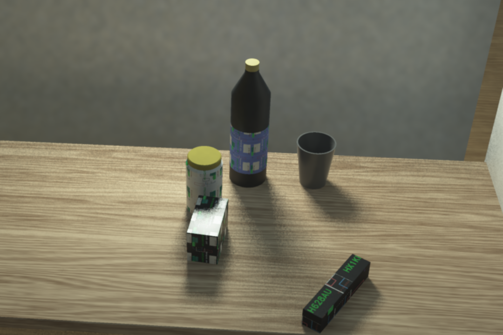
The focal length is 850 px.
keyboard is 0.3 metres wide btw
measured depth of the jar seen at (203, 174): 1.82 metres
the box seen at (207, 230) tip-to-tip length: 0.14 metres
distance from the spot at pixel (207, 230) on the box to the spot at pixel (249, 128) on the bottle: 0.27 metres
